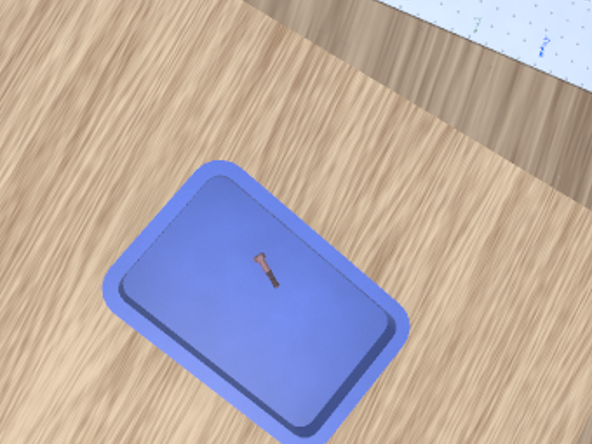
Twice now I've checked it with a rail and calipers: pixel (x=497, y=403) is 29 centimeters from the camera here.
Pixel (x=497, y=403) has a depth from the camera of 29 centimeters.
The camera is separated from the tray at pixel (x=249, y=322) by 27 centimeters.
